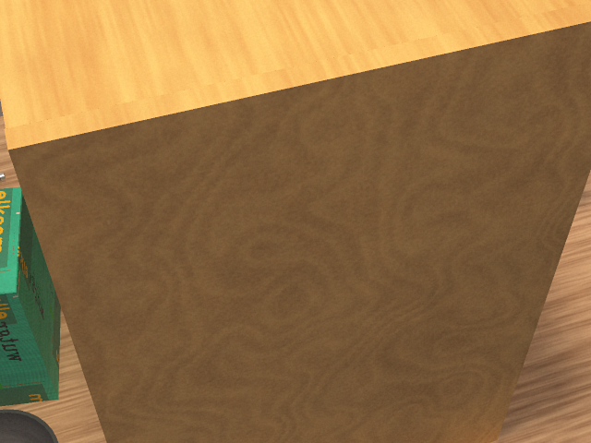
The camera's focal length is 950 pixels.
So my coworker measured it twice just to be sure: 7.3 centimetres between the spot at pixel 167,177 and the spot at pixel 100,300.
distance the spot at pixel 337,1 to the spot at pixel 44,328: 36.5 centimetres
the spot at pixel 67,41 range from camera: 35.7 centimetres
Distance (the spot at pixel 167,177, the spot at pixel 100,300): 7.3 centimetres
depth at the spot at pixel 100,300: 39.5 centimetres
